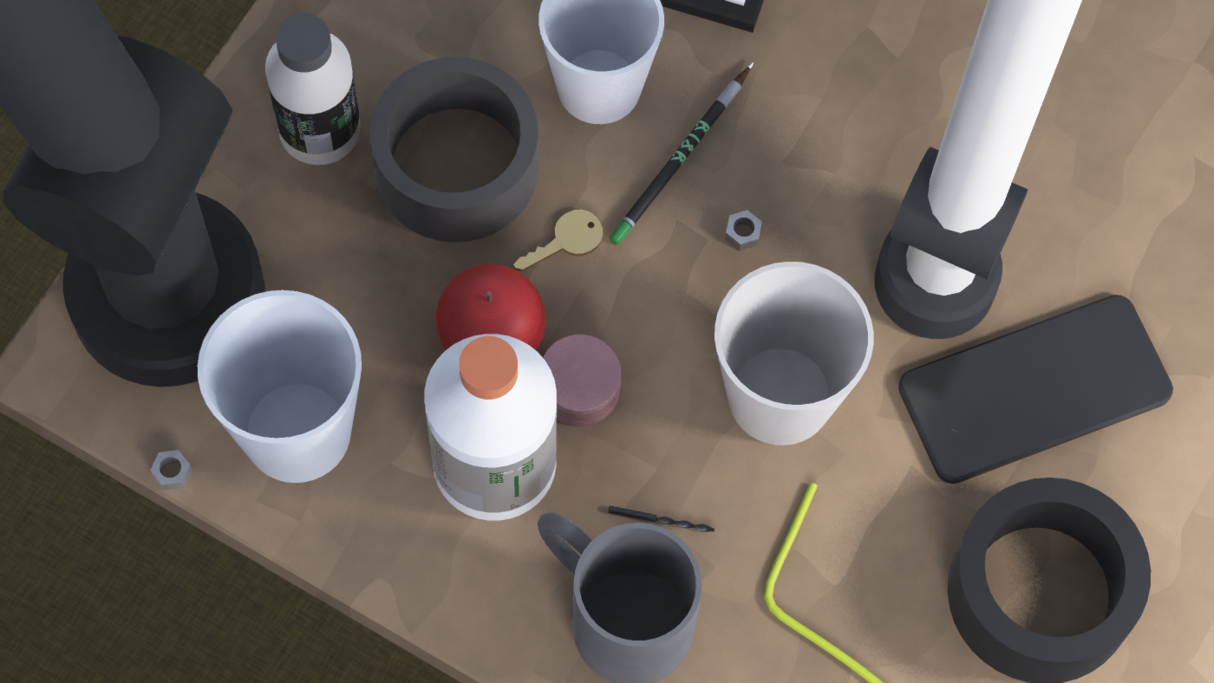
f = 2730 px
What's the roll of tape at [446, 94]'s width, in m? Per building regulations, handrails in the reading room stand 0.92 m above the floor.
0.09

